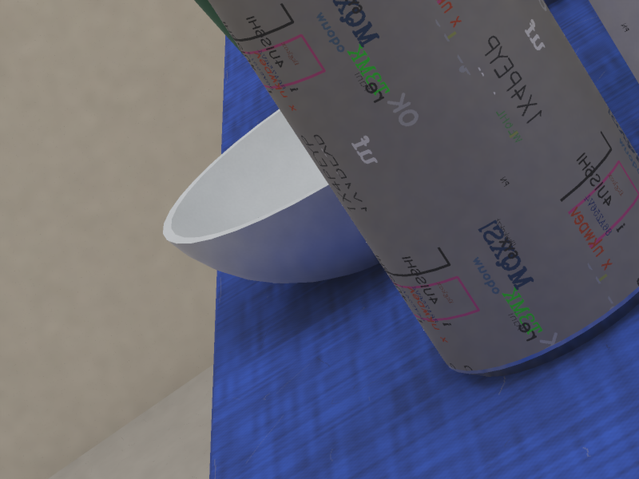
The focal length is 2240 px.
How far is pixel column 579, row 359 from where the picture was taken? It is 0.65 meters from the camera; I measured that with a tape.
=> Based on your figure, 0.65 meters.
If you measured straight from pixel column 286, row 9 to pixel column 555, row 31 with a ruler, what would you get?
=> Straight line: 0.08 meters.
